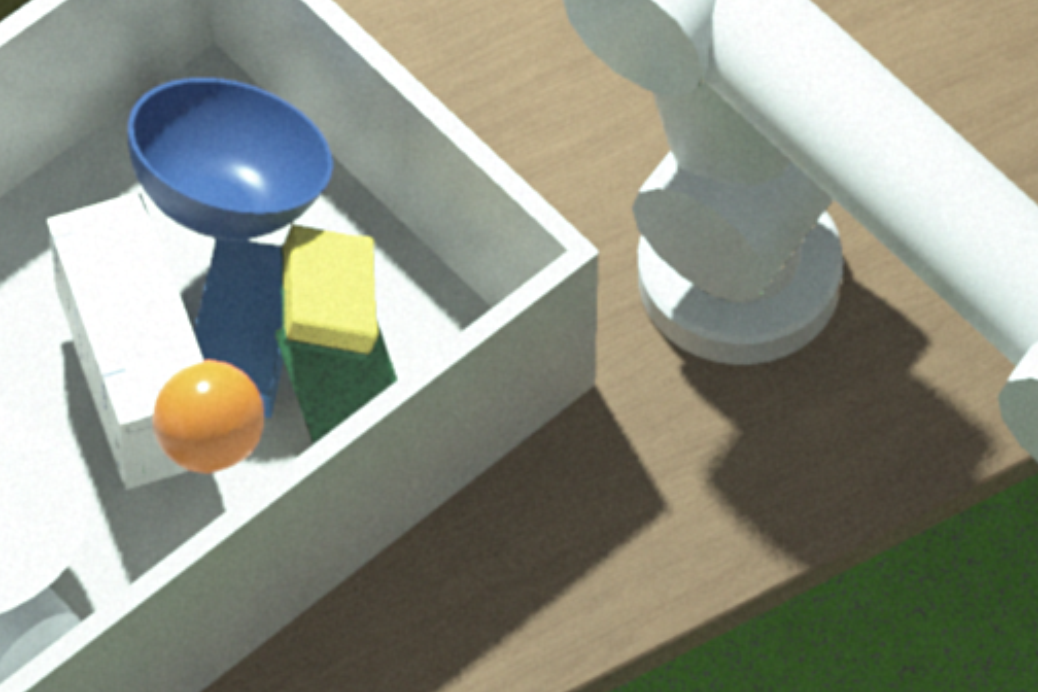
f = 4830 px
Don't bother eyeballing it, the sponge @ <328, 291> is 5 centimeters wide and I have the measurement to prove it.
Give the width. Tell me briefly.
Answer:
5 centimeters
